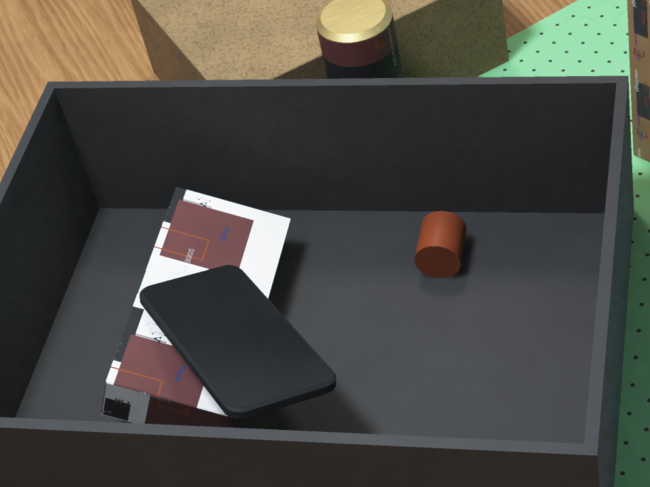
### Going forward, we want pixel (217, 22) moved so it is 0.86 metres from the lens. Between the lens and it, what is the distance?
1.16 metres.

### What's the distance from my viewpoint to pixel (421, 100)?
1.027 metres.

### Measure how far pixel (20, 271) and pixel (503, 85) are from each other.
0.341 metres.

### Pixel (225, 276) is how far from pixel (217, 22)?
0.24 metres.

